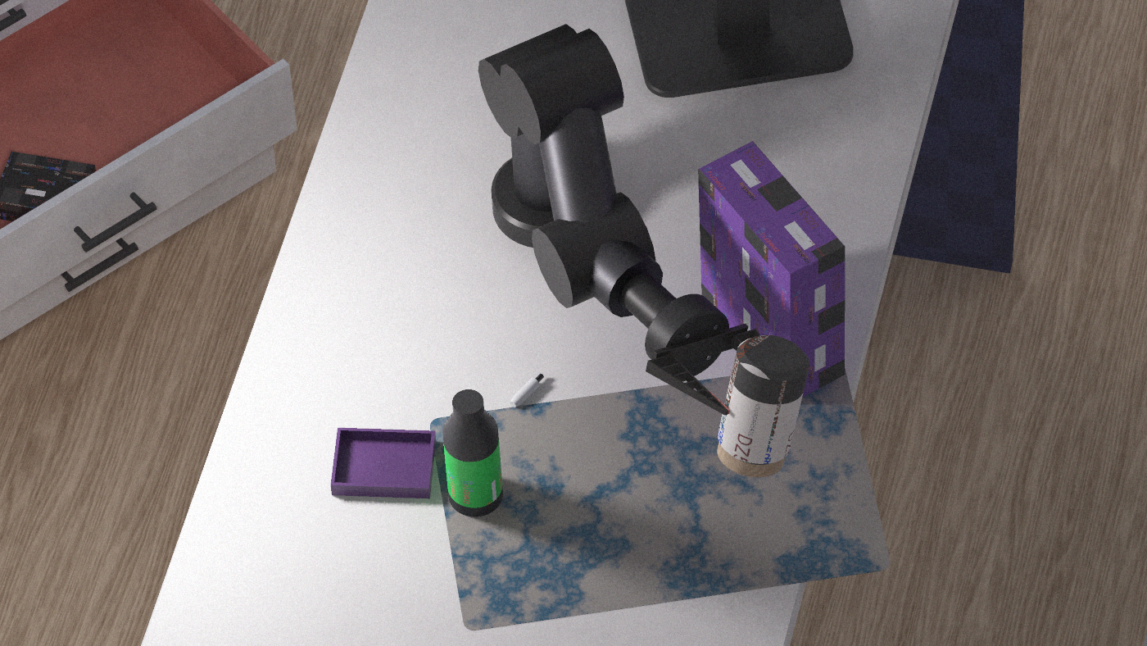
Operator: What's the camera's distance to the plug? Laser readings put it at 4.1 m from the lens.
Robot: 4.1 m
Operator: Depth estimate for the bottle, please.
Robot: 3.98 m
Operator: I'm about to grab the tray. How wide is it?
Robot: 0.08 m
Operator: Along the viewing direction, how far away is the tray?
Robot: 4.07 m
